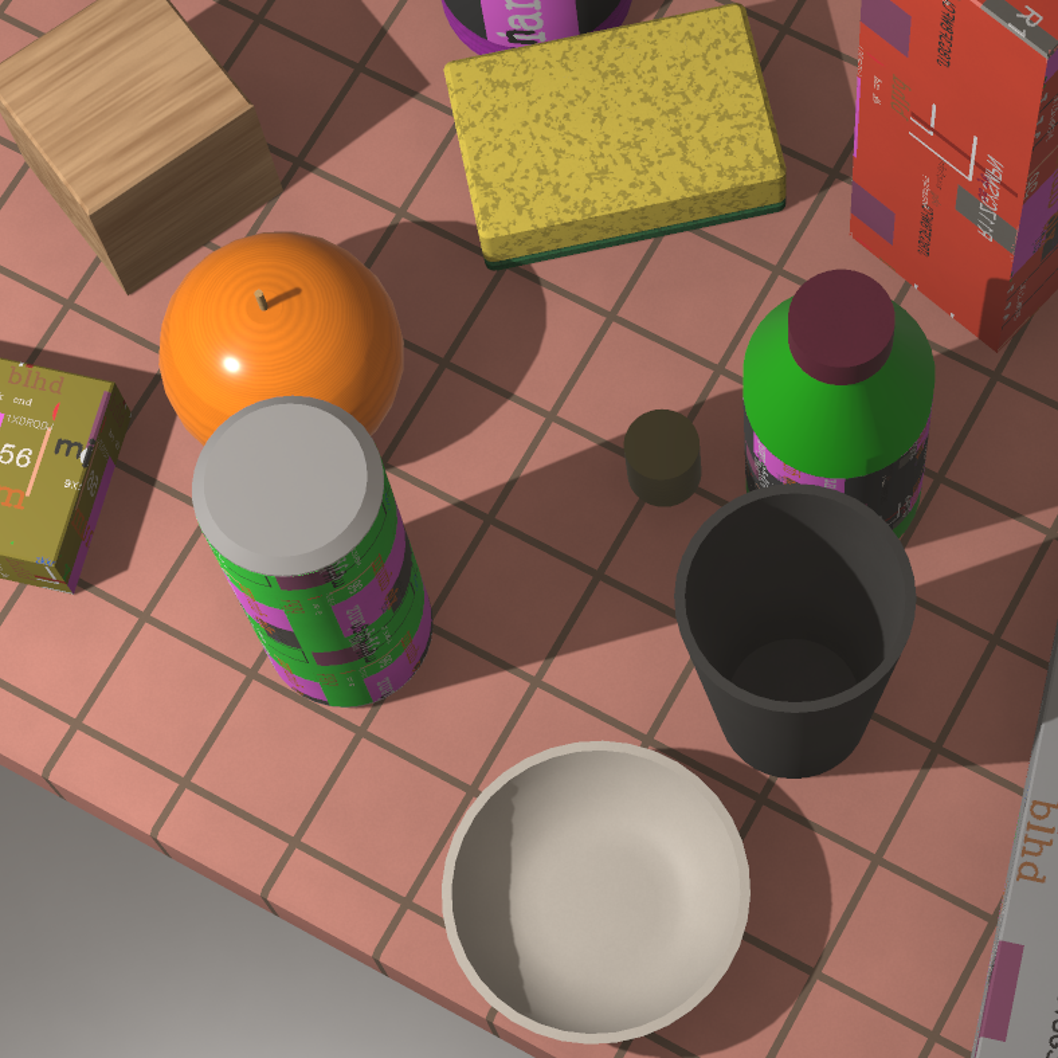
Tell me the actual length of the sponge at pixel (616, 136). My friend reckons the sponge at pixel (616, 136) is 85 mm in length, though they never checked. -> It measures roughly 101 mm.
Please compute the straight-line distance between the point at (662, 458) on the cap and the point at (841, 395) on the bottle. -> Somewhere around 103 mm.
